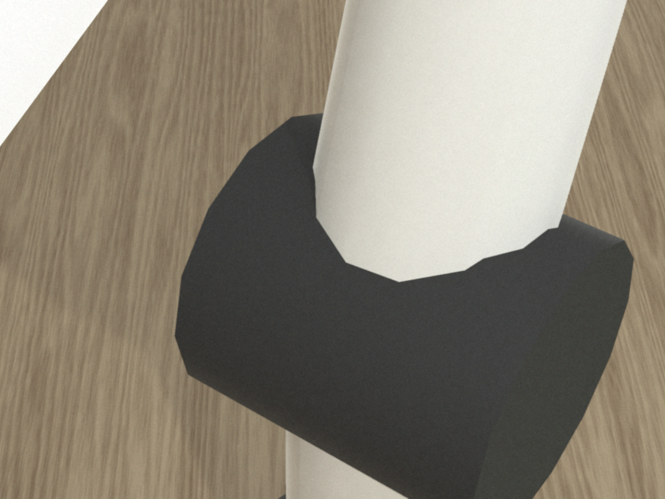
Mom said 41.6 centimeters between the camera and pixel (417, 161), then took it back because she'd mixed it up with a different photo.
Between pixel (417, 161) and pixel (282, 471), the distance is 30.6 centimeters.
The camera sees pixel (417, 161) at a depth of 37.8 centimeters.
